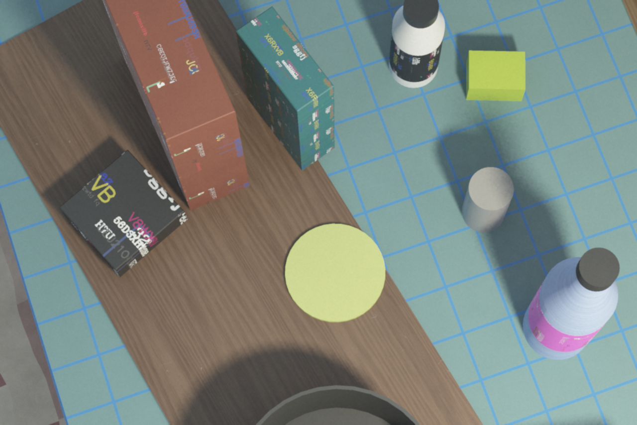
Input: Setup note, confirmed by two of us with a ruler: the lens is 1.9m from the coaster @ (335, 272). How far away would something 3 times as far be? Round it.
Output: 5.7m
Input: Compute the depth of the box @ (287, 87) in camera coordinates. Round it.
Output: 1.7m
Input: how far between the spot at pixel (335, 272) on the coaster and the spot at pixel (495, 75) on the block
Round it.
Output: 0.3m
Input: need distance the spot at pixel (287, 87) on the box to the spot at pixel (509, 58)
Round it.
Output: 0.3m
